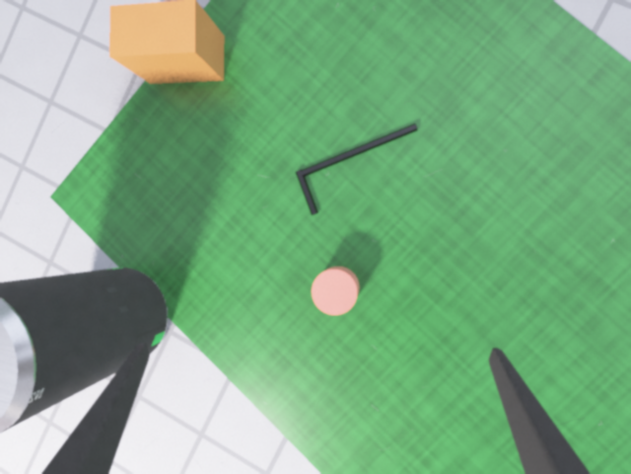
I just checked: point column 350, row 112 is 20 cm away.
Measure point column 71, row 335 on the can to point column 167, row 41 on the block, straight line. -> 12.1 cm
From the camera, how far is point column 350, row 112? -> 20 cm
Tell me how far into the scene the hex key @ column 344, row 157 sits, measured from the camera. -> 19.7 cm
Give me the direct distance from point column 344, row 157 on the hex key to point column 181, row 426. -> 15.4 cm
